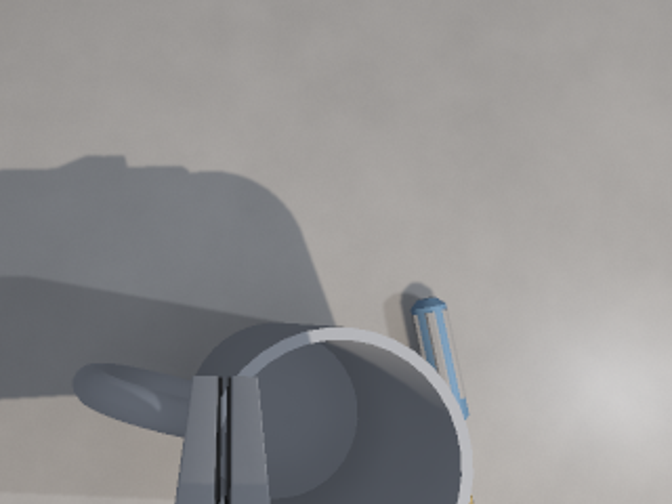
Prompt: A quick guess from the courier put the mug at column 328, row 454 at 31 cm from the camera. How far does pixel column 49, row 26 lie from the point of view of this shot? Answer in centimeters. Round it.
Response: About 22 cm.

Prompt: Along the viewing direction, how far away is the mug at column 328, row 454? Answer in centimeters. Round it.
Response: About 23 cm.

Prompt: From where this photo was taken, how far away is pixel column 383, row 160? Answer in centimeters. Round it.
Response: About 25 cm.

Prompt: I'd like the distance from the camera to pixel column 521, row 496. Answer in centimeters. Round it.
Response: About 26 cm.

